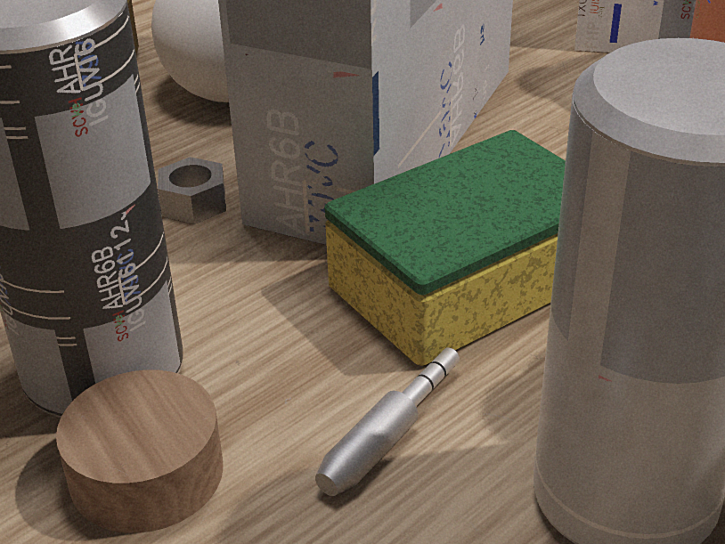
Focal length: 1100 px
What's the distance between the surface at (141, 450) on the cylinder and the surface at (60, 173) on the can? Looks like 0.08 m.
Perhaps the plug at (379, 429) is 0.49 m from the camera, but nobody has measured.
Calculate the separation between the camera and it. Maybe 0.33 m.
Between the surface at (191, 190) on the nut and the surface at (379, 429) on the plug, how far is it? 0.15 m or so.
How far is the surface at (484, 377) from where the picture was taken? It's roughly 0.36 m from the lens.
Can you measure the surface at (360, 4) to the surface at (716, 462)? That's roughly 0.18 m.
